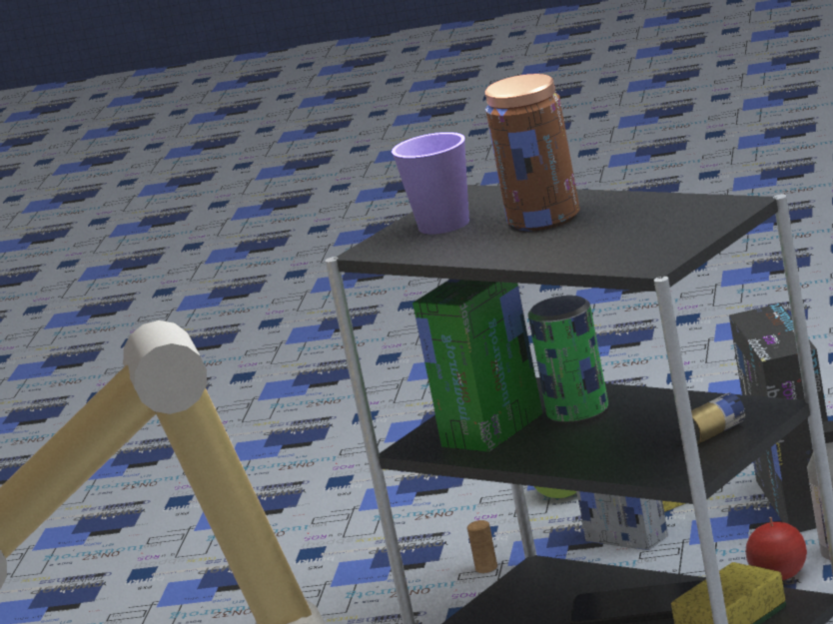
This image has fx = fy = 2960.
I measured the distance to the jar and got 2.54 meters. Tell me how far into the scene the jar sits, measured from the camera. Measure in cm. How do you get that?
Distance from the camera = 254.0 cm (your figure)
There's nothing to calculate: the depth is 254.0 cm.
